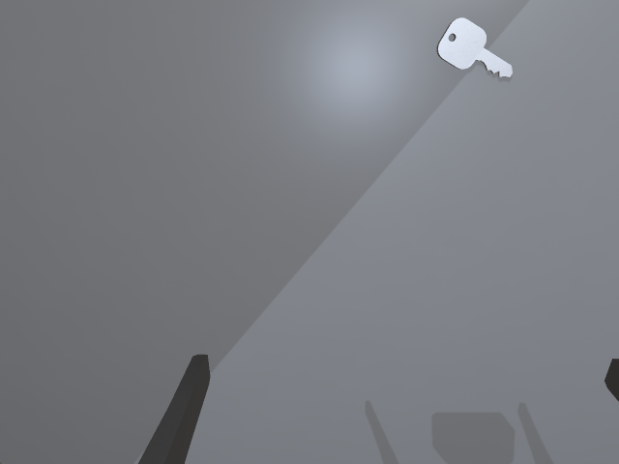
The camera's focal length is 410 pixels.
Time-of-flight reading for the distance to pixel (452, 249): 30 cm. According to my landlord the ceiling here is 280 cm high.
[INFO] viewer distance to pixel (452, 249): 30 cm
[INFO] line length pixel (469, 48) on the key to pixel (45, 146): 28 cm
